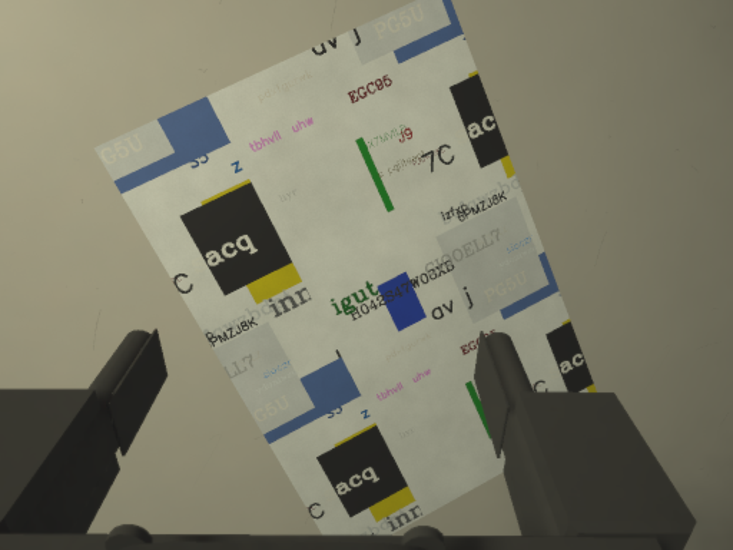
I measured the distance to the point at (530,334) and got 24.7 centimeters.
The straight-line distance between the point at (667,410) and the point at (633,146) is 14.3 centimeters.
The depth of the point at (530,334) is 24.7 centimeters.
